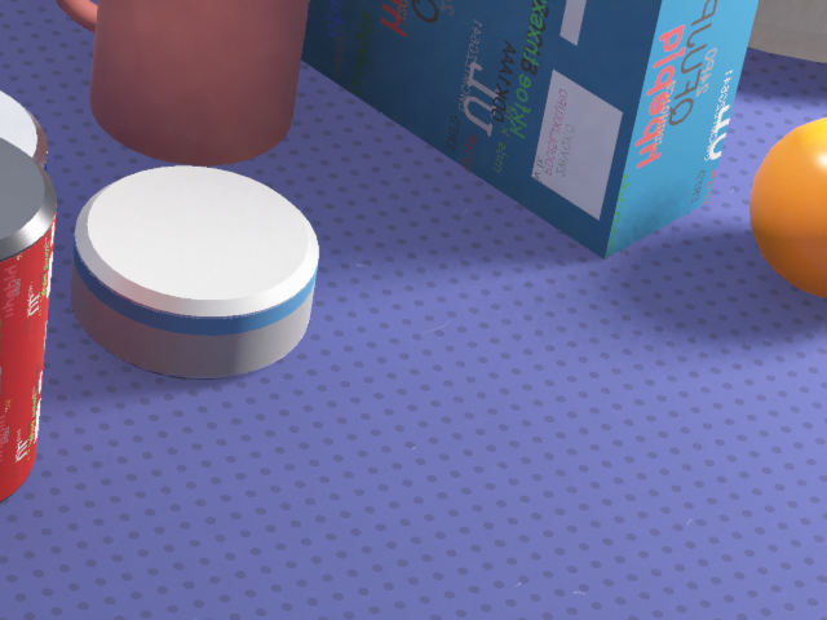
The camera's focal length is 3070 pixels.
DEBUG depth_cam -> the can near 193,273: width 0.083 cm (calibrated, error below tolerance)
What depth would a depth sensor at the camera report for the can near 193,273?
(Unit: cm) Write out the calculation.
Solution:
0.083 cm can't be right, so I'll go by the picture.
Real size: about 8.3 cm
Edge pixels: (73, 262), (315, 283)
Size in pixels = sqrt((315 - 73)^2 + (283 - 262)^2) = 243 px
Depth = focal length * real size / size in pixels = 3070 * 8.3 / 243 = 104.9 cm
